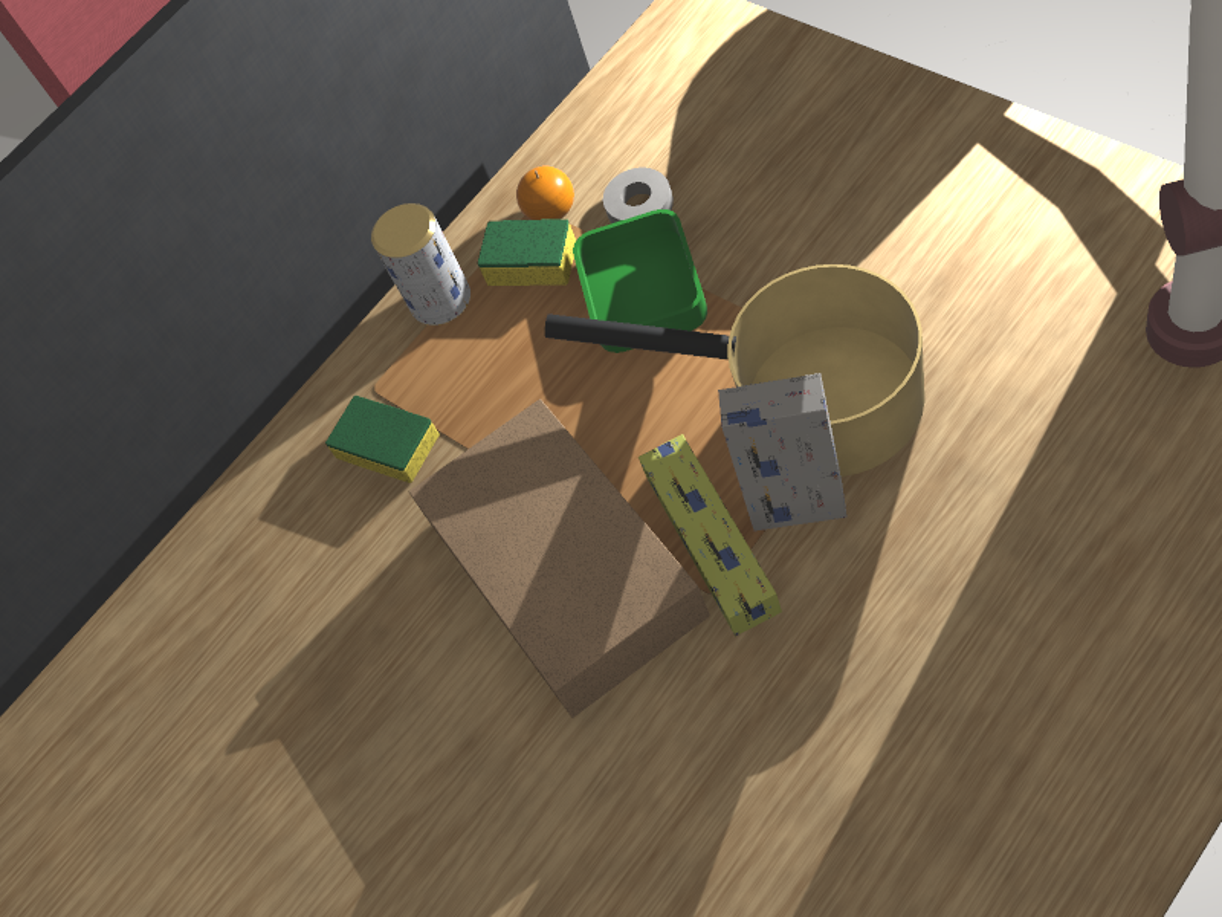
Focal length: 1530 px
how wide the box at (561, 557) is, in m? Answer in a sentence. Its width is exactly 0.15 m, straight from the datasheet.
No need to estimate: it's 0.15 m.
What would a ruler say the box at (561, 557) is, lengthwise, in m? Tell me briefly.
0.26 m.
